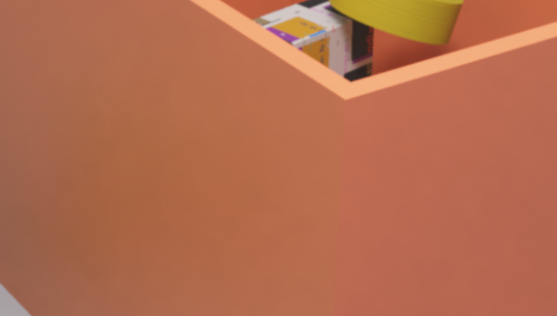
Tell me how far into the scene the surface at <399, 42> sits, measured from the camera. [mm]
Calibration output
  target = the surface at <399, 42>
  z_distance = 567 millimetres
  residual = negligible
567 millimetres
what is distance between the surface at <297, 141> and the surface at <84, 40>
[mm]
107 millimetres
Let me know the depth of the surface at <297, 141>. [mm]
379 millimetres
